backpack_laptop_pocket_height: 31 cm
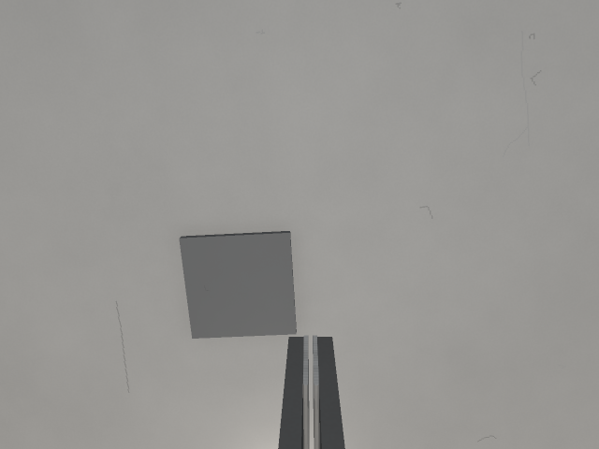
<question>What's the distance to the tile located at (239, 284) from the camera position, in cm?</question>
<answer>18.4</answer>
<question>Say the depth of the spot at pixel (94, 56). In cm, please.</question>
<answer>16.5</answer>
